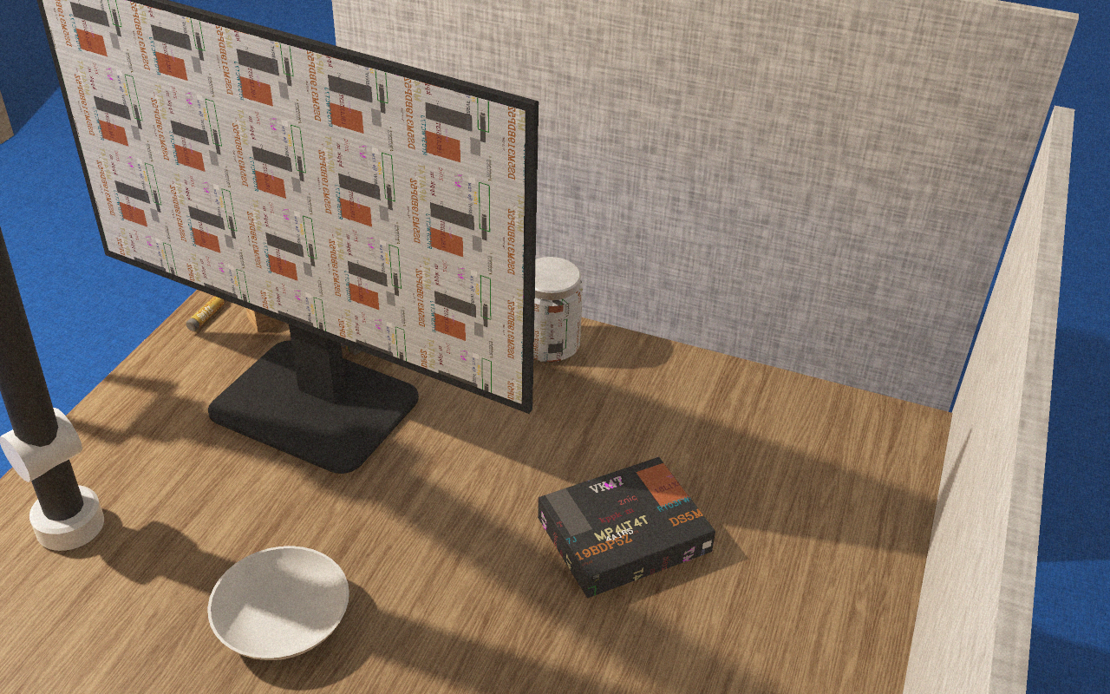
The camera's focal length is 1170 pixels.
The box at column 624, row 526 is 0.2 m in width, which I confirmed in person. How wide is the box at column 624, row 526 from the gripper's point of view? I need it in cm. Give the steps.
Real size = 20.0 cm (as stated)
No estimate is needed, so the answer is 20.0 cm.
